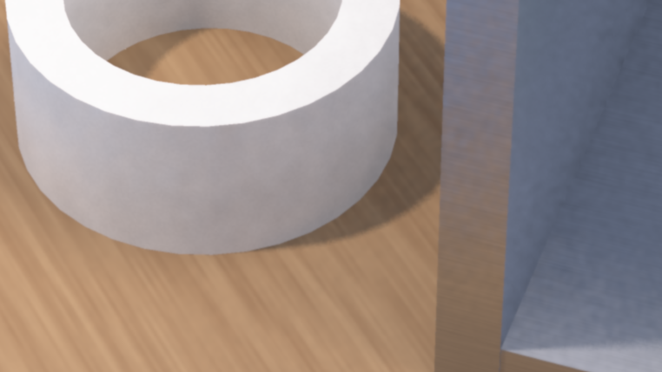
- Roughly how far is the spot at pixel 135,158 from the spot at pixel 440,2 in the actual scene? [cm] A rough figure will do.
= 13
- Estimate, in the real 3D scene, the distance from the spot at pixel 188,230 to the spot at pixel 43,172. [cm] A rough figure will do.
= 5
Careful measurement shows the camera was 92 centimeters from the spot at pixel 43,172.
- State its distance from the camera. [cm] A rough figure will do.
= 92
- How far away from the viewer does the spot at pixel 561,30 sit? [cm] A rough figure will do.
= 84
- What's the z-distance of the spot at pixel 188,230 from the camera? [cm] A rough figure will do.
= 90
